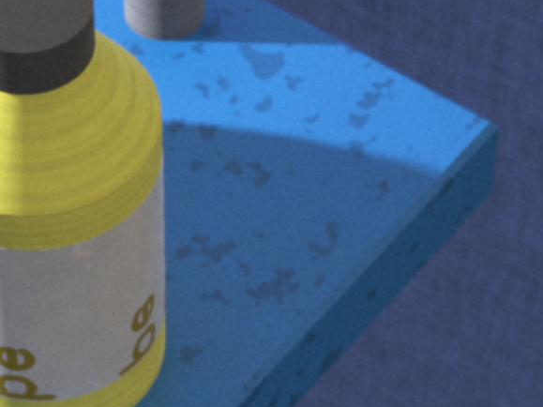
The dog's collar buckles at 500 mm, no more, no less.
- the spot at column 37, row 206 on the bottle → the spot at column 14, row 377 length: 60 mm
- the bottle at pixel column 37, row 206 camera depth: 636 mm
